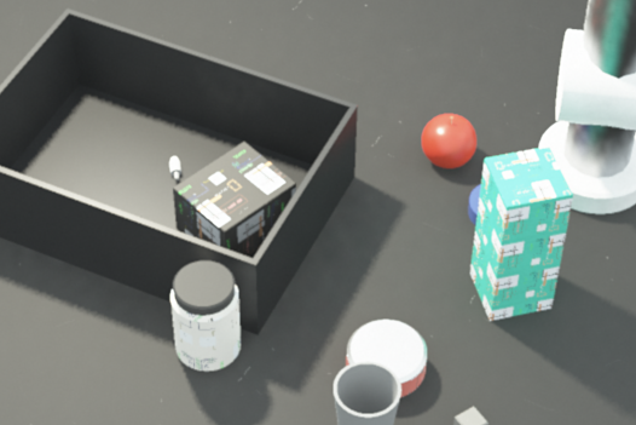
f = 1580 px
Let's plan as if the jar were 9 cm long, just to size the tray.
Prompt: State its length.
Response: 12 cm

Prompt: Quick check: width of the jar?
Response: 7 cm

